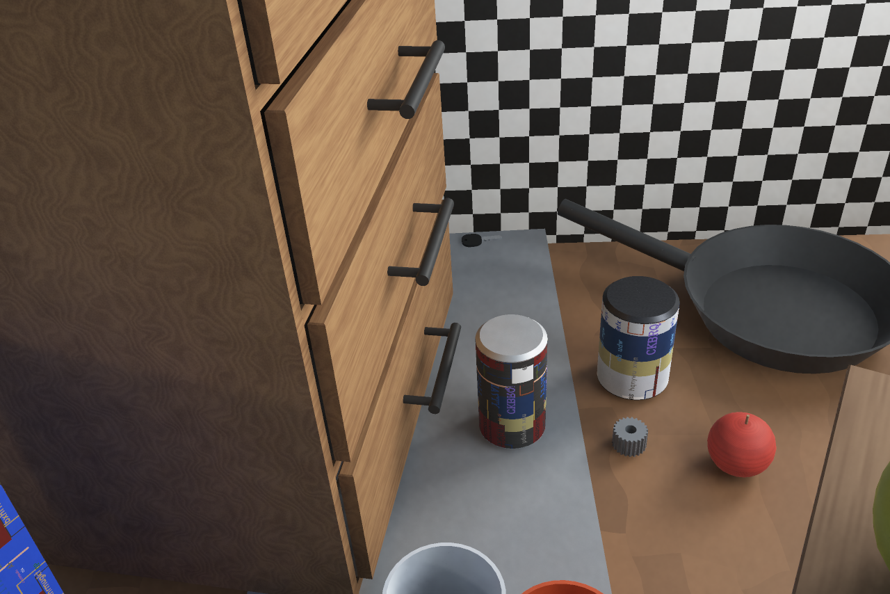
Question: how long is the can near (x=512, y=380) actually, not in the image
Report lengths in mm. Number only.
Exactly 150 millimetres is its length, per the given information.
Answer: 150

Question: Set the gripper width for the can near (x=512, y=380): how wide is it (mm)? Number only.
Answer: 72

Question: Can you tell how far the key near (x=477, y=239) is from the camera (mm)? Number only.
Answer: 1257

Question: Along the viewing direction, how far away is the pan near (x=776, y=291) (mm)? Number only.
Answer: 1122

